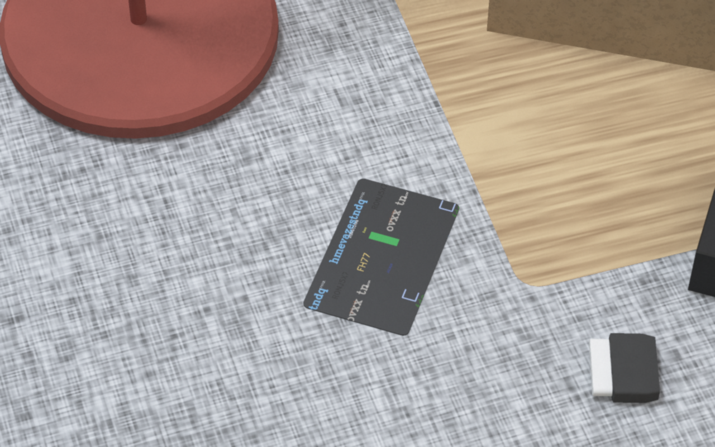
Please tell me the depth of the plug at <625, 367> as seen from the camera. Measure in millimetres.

about 1006 millimeters

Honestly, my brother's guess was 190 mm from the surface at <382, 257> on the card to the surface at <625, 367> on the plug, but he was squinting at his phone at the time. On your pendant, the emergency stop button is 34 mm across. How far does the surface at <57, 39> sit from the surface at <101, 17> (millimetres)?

about 28 millimeters

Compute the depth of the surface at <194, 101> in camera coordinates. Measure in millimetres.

about 1101 millimeters

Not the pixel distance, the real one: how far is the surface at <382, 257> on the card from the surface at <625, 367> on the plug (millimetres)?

about 134 millimeters

